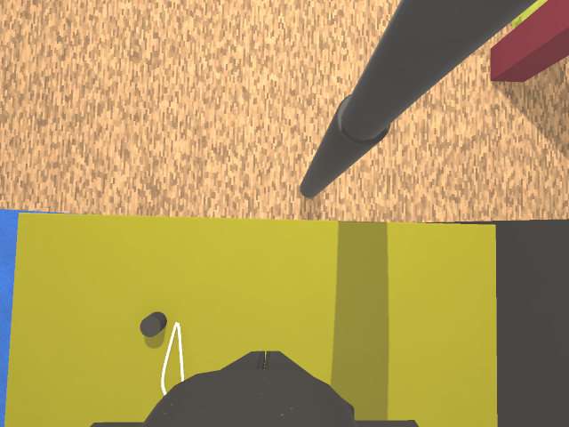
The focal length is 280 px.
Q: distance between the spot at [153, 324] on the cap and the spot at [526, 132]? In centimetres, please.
It comes to 168cm.
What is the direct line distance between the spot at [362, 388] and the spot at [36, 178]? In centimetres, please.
Approximately 155cm.
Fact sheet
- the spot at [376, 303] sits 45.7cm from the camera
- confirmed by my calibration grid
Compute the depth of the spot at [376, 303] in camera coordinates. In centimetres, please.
According to the information above, 45.7cm.
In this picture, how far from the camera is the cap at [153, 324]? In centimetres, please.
It's 42.6cm away.
